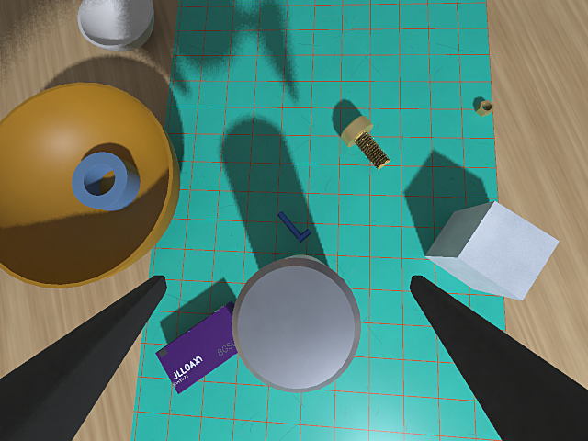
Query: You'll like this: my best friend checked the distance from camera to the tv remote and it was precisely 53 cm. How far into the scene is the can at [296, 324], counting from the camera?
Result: 12.3 cm
